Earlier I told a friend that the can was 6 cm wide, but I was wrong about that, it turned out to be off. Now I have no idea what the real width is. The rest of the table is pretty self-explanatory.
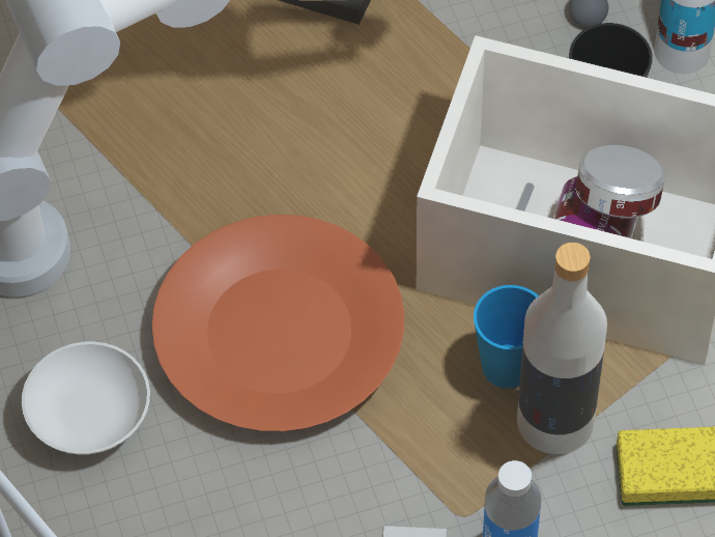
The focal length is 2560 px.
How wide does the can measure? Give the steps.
Distance from the camera: about 249.4 cm
Endpoints: (578, 173), (663, 190)
Apparent size = sqrt((663 - 578)^2 + (190 - 173)^2) = 87 px
Physical size = distance from the camera * apparent size / focal length = 249.4 * 87 / 2560 = 8.5 cm
